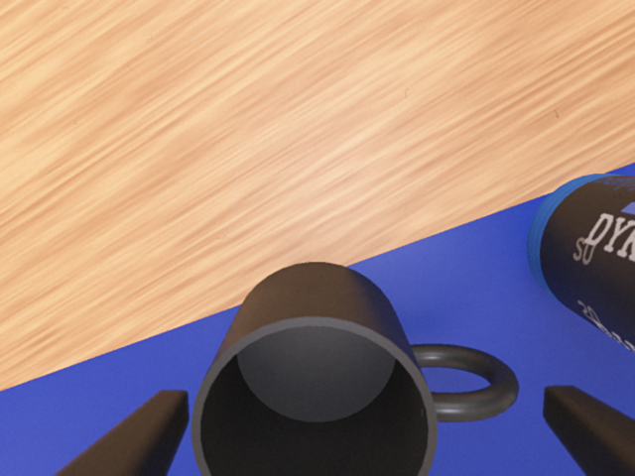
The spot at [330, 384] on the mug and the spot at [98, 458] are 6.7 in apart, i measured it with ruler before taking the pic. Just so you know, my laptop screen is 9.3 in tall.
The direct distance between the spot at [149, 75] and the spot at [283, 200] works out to 3.1 in.
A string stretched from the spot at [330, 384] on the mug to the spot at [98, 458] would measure 6.7 in.
